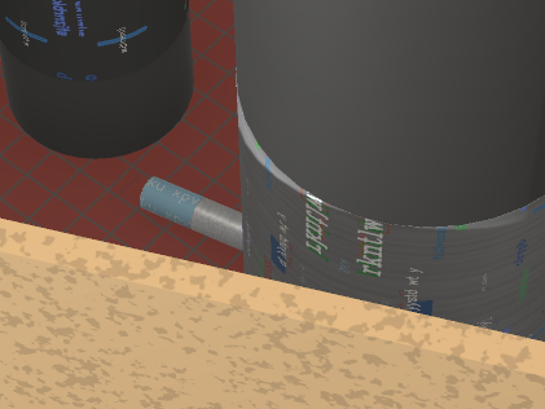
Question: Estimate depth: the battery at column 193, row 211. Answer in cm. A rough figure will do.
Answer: 68 centimeters.

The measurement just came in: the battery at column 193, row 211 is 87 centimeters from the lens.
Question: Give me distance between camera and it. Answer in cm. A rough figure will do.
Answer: 87 centimeters.

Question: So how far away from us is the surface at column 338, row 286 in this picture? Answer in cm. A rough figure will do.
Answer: 68 centimeters.

